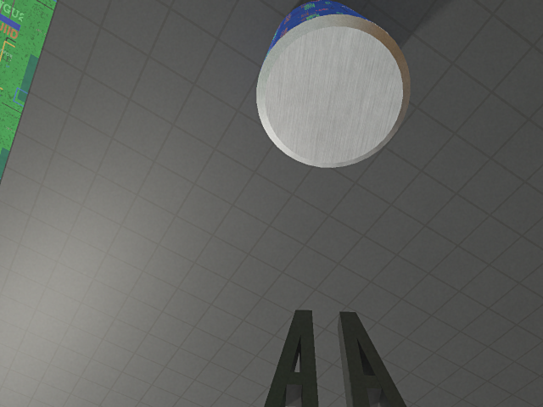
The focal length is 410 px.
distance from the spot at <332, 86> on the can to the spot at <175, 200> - 21 cm
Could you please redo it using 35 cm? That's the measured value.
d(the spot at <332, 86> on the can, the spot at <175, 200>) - 35 cm
